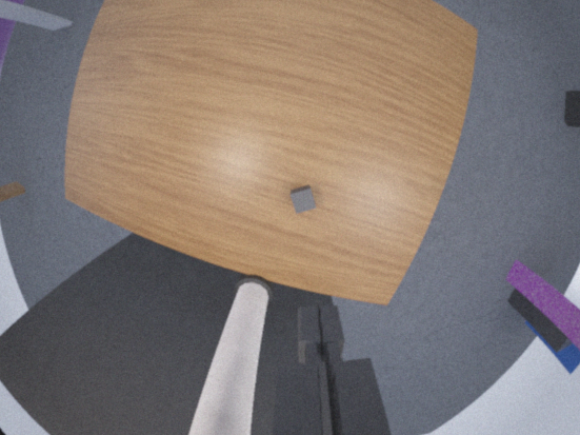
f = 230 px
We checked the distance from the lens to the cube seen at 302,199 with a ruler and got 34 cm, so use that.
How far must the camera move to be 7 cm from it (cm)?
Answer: 27
